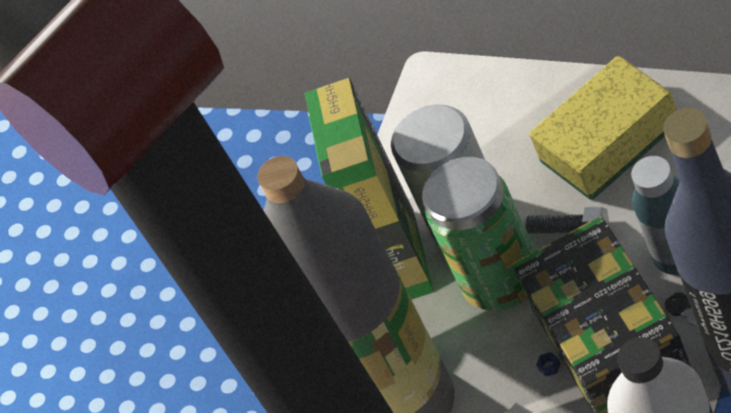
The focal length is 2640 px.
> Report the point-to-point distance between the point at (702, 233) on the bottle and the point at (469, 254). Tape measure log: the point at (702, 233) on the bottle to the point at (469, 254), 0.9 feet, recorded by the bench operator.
0.9 feet
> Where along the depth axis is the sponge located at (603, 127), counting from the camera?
7.4 feet
